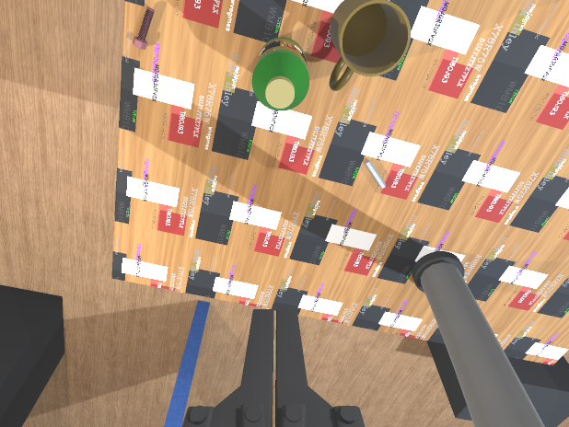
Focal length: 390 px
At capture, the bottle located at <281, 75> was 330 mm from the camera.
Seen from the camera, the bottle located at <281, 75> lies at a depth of 330 mm.
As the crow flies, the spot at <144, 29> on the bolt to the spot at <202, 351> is 1545 mm.
